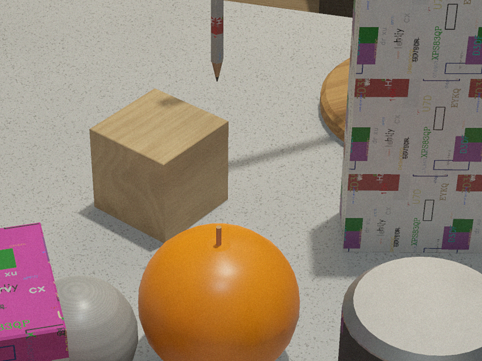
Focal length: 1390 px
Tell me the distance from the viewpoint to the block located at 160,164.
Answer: About 733 mm
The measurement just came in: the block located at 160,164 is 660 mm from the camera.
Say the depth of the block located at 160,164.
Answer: 660 mm
